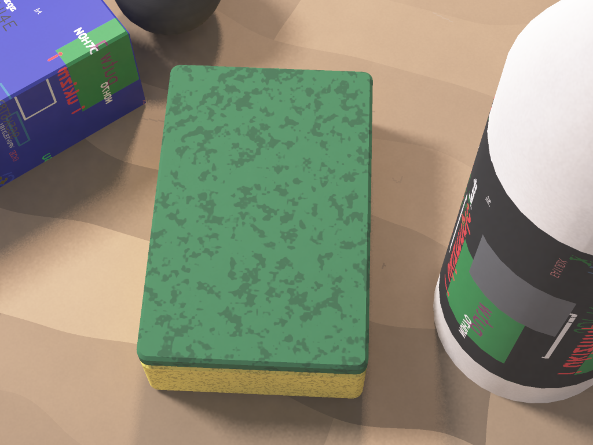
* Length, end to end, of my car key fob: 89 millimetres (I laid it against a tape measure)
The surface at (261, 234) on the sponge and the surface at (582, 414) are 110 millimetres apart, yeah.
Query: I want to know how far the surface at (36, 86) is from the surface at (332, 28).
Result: Straight-line distance, the surface at (36, 86) to the surface at (332, 28): 113 millimetres.
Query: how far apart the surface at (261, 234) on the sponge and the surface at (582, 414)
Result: From the surface at (261, 234) on the sponge to the surface at (582, 414) it is 110 millimetres.
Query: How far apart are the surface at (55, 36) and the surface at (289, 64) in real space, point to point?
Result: The direct distance between the surface at (55, 36) and the surface at (289, 64) works out to 85 millimetres.
